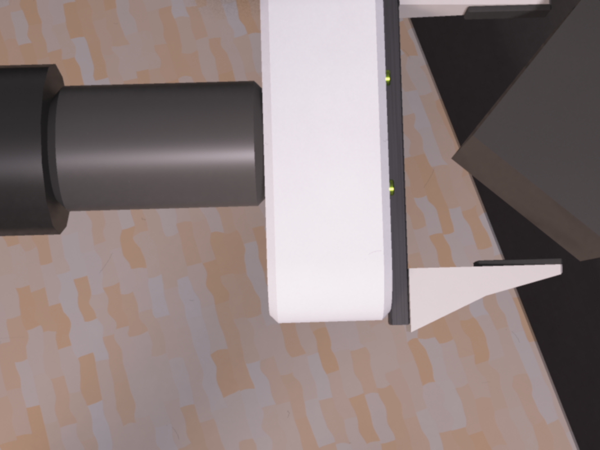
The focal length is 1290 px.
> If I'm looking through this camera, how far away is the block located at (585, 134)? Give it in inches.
15.1 inches
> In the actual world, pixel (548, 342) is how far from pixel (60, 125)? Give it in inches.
28.5 inches
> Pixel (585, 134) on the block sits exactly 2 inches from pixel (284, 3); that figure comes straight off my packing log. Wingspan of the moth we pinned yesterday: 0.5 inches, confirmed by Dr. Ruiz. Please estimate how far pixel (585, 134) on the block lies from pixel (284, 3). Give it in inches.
2 inches
